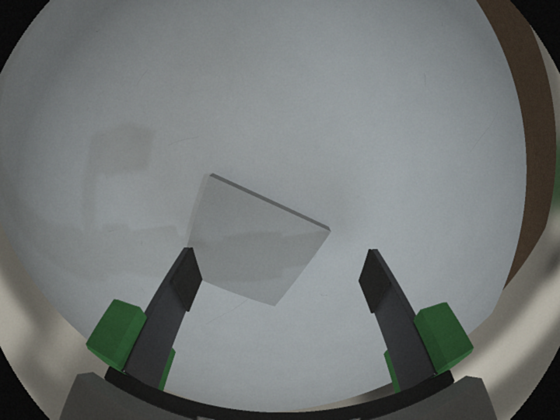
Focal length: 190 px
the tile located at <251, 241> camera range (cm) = 11.3
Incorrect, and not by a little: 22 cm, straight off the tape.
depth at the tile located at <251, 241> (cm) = 22
